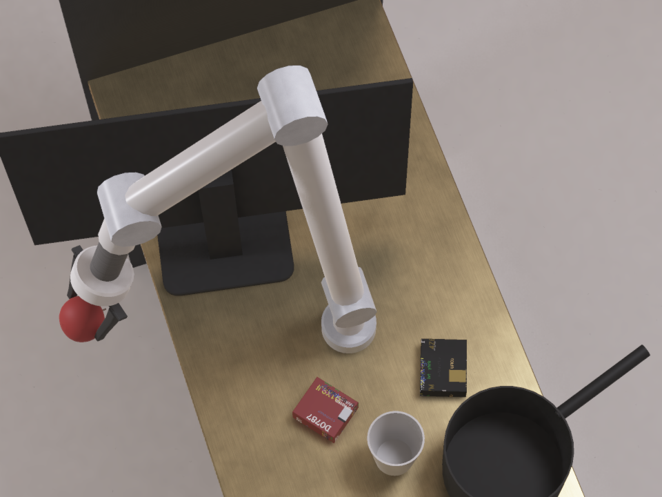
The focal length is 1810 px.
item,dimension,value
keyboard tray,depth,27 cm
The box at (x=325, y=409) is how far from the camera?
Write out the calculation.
Real size ≈ 8.2 cm
Endpoints: (303, 396), (347, 423)
Apparent size = √((347 - 303)² + (423 - 396)²) = 52 px
Depth = focal length × real size / apparent size = 1810 × 8.2 / 52 = 285.4 cm
